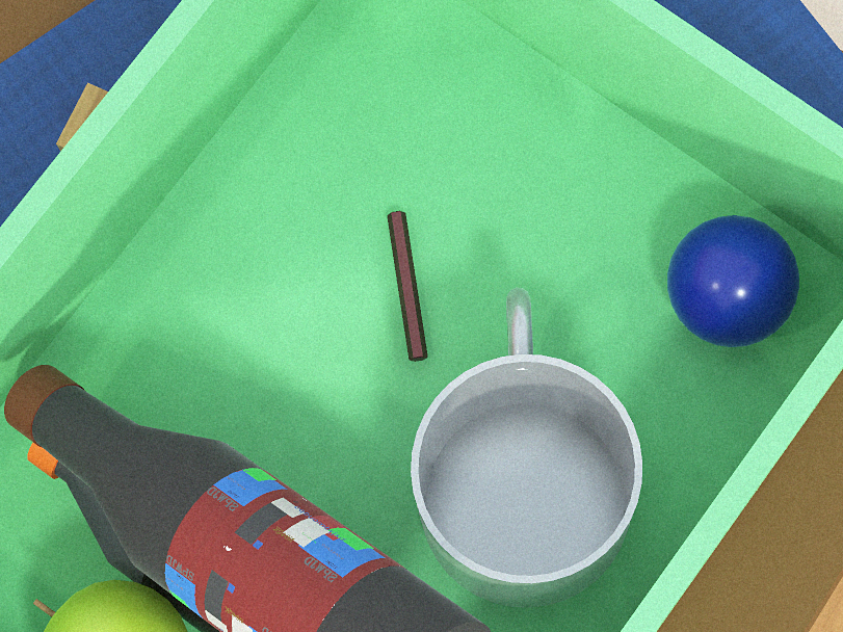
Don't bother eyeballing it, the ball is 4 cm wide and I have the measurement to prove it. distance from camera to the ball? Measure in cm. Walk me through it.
Real size = 4.0 cm (your figure)
Opposite edges: (667, 281), (798, 281)
Size in pixels = 798 - 667 = 131 px
Focal length ≈ 2300 px
Depth = focal length × real size / size in pixels = 2300 × 4.0 / 131 = 70.2 cm
